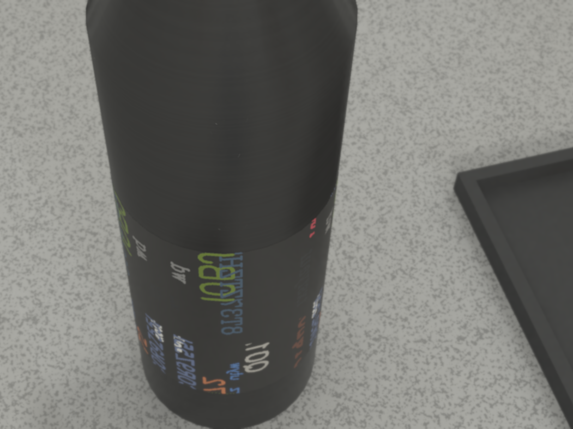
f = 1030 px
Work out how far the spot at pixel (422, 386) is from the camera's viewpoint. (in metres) 0.513 m
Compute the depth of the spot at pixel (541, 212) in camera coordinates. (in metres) 0.575 m
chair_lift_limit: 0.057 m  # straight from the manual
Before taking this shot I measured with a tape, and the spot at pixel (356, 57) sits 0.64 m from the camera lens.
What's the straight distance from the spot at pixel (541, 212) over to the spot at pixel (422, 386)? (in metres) 0.129 m
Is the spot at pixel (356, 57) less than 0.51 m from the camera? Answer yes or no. No
